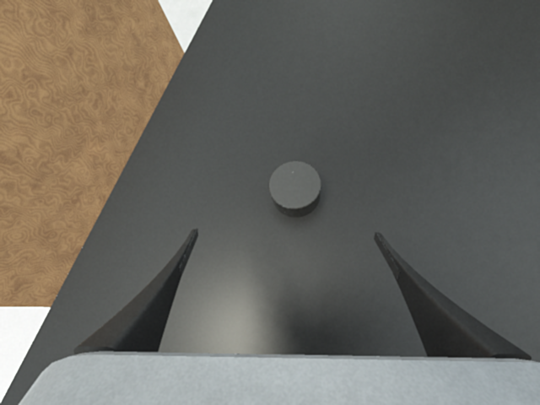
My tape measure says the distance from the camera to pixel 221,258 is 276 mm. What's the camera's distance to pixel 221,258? 276 mm.
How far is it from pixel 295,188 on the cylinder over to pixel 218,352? 159 mm.
